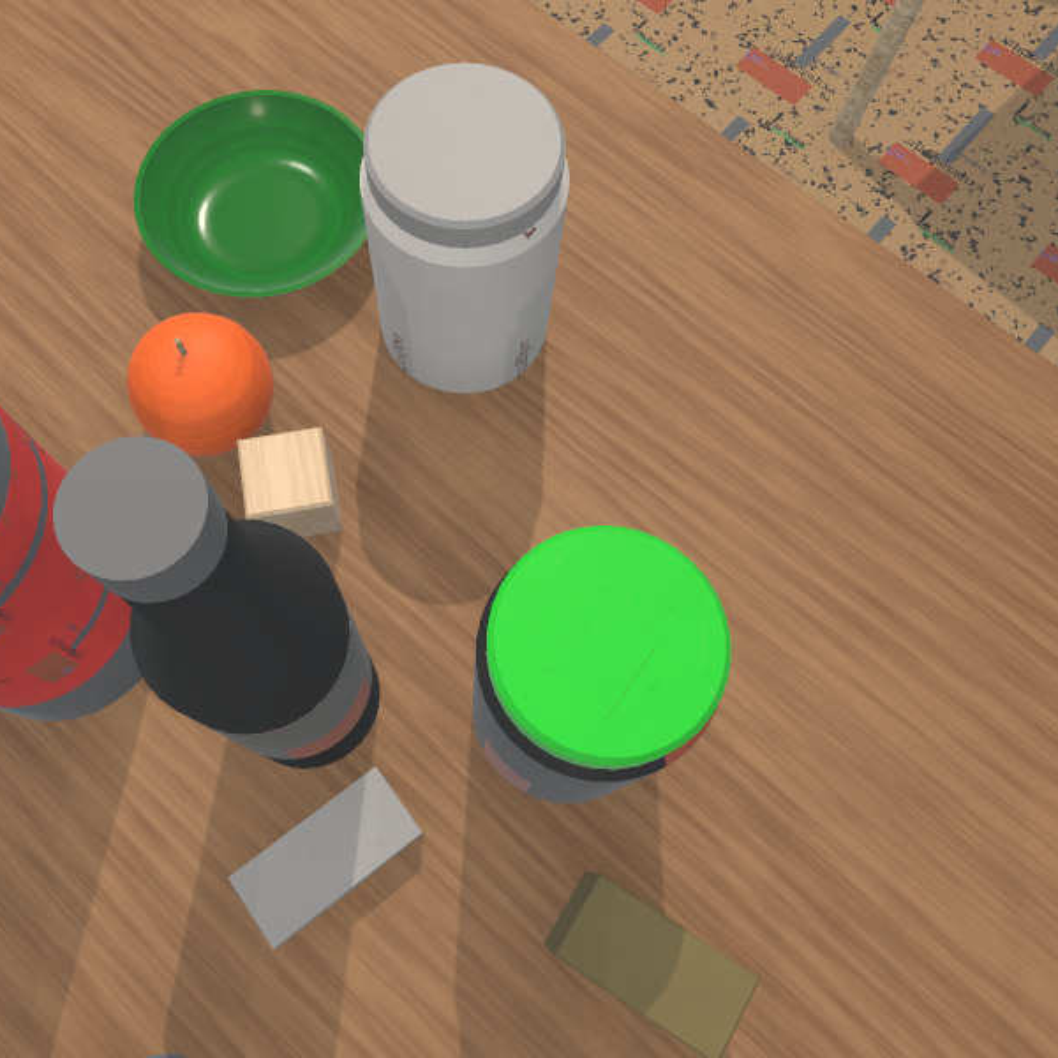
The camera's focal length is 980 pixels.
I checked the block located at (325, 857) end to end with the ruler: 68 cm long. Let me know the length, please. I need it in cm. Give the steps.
68 cm can't be right, so I'll go by the picture.
Depth ~ 37.4 cm
Edges: (251, 913), (398, 802)
Size in pixels = sqrt((398 - 251)**2 + (913 - 802)**2) = 184 px
True size = depth * size in pixels / focal length = 37.4 * 184 / 980 = 7.0 cm
